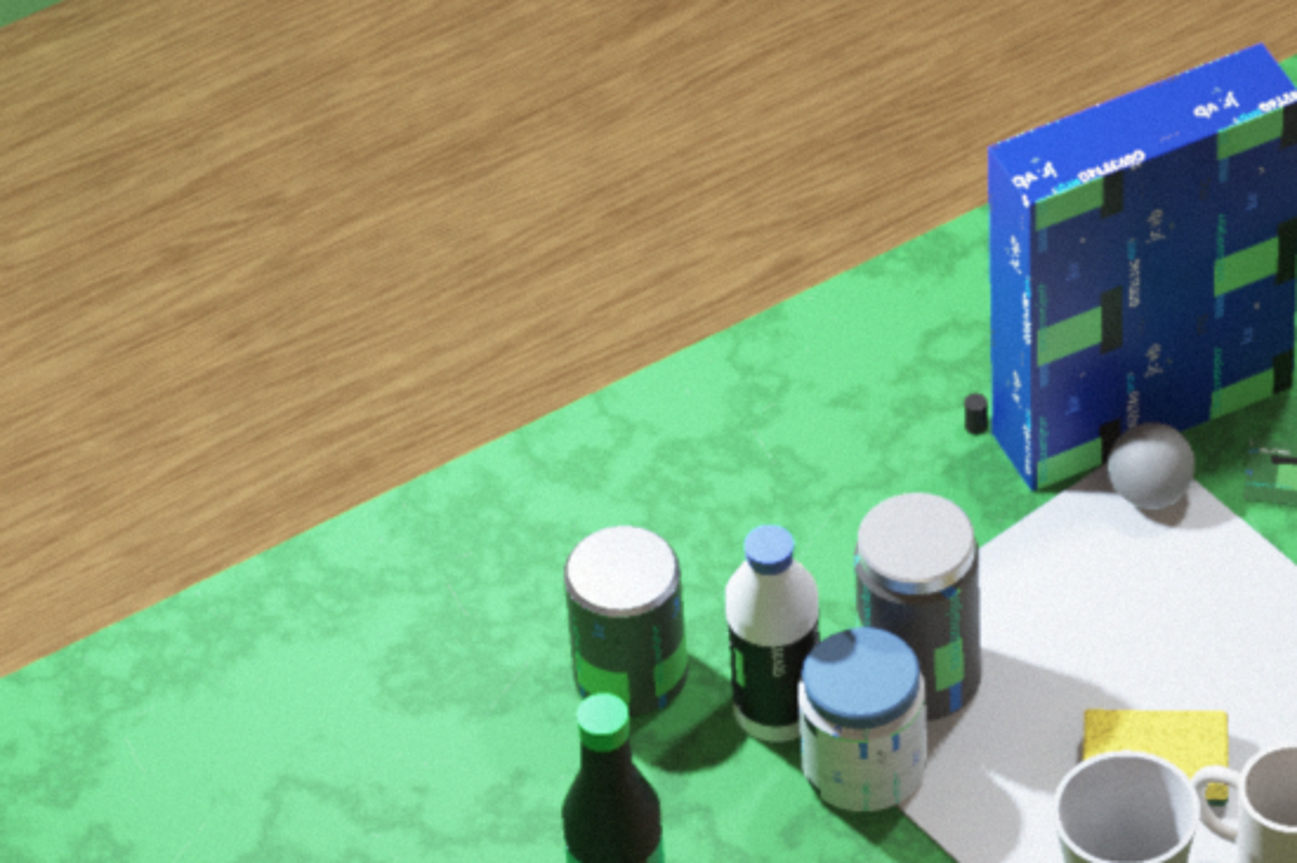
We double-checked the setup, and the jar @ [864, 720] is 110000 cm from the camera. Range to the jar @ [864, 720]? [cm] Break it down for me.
110000 cm can't be right, so I'll go by the picture.
Physical size ~ 7.8 cm
Opposite edges: (800, 719), (925, 719)
Size in the image = 925 - 800 = 125 px
Focal length ~ 6310 px
Distance from the camera = focal length * physical size / size in the image = 6310 * 7.8 / 125 = 393.7 cm
